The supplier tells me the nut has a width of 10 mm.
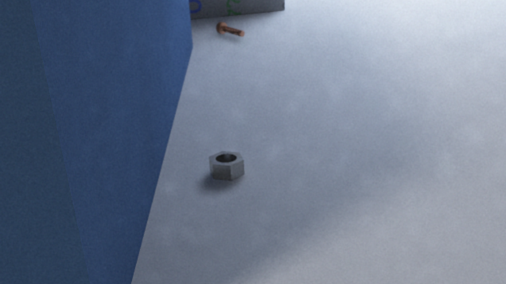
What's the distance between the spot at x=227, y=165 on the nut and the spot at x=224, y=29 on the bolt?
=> ~159 mm.
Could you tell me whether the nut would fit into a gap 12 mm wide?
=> Yep.
